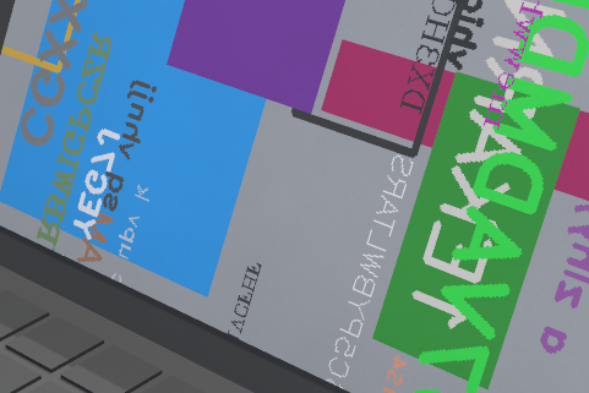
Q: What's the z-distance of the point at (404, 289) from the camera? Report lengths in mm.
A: 308 mm.
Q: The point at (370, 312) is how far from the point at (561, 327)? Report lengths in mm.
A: 43 mm.
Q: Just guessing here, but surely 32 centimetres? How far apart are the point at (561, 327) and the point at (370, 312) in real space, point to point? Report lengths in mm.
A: 43 mm.
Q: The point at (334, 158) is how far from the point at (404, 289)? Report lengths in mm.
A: 33 mm.
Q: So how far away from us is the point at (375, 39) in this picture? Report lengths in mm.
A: 317 mm.
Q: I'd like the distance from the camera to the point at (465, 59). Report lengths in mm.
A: 304 mm.
